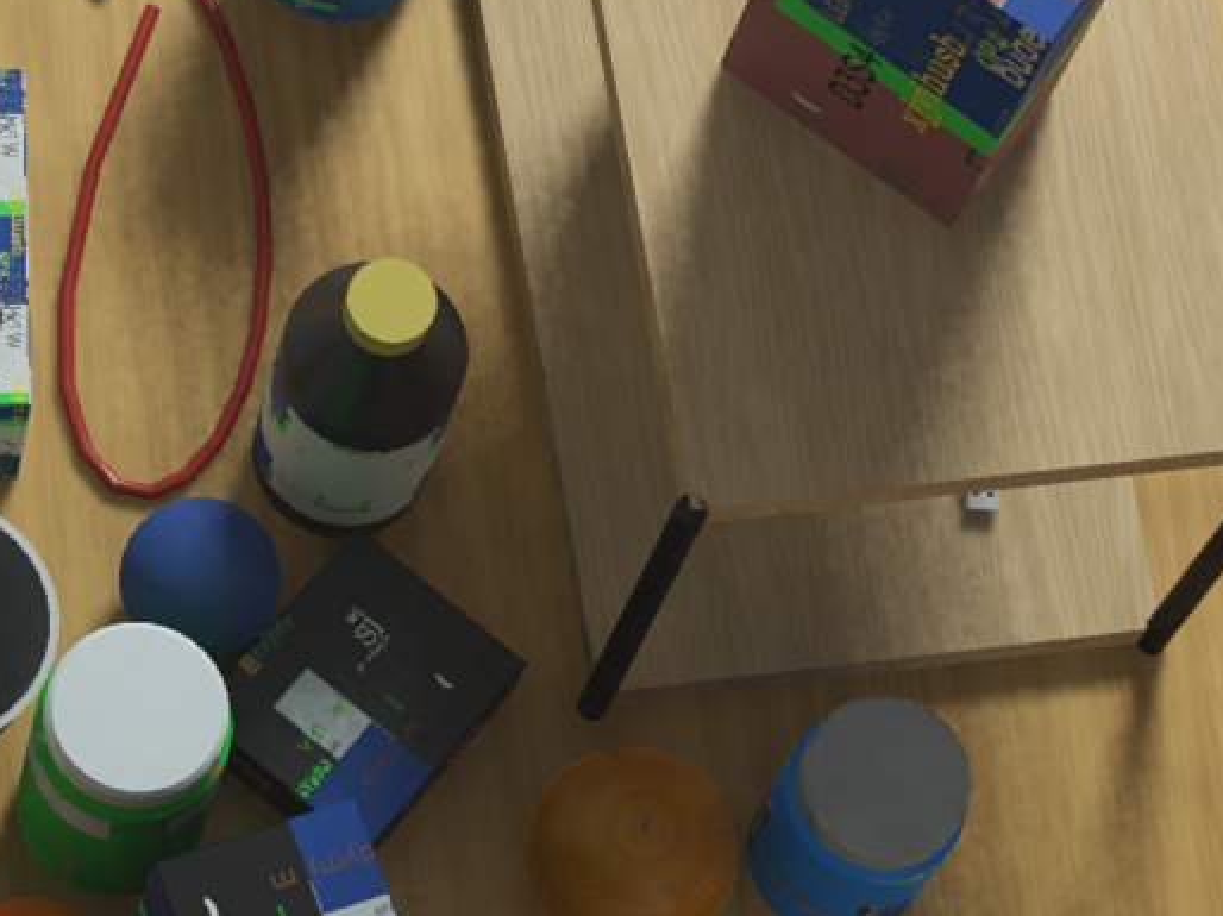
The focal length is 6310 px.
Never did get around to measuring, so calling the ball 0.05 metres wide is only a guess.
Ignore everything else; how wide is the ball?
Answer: ~0.06 metres.
